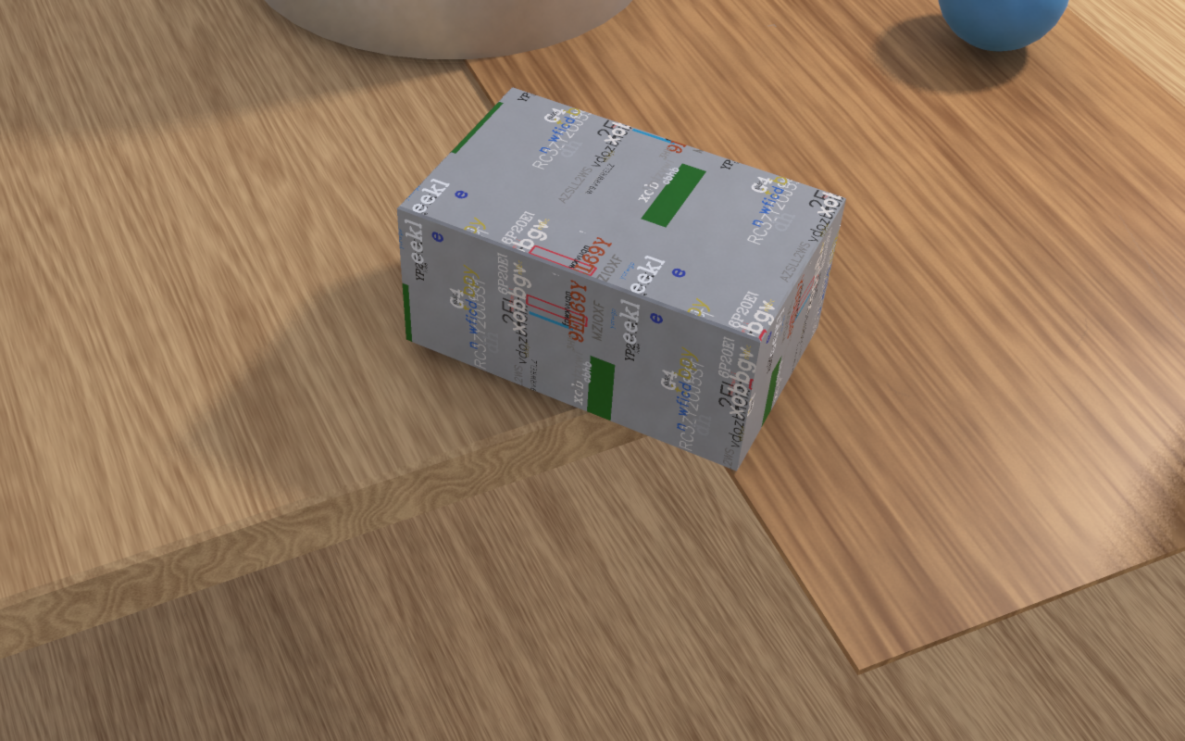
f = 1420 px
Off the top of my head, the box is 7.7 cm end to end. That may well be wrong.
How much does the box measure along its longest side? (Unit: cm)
14.1

